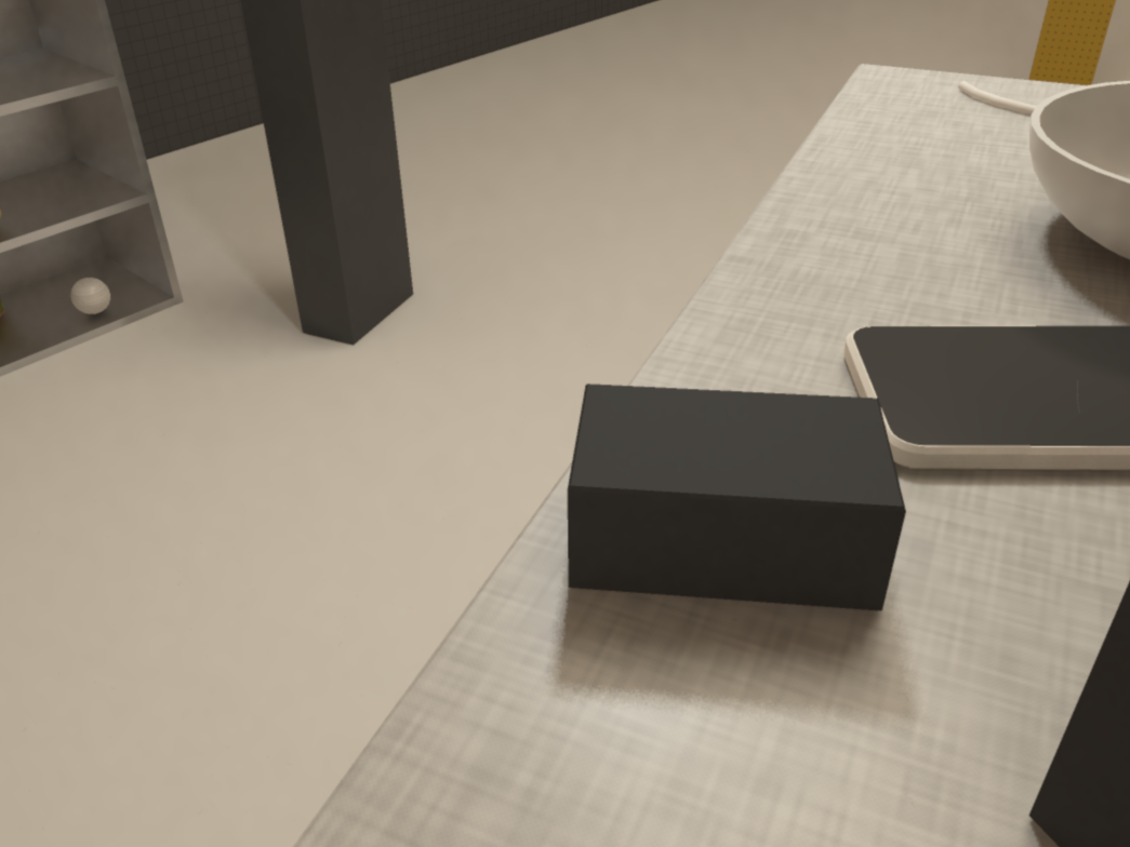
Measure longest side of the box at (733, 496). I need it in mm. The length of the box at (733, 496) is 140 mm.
It's 140mm long.
